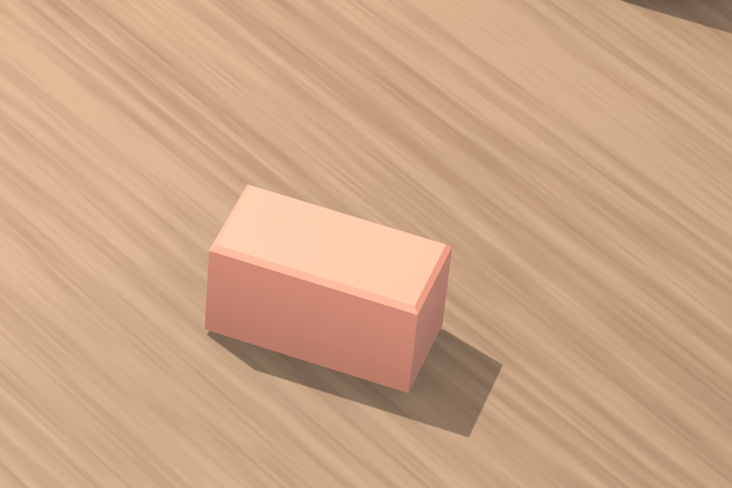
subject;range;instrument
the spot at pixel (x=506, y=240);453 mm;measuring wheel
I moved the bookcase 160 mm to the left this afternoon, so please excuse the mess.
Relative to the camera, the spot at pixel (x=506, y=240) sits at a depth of 453 mm.
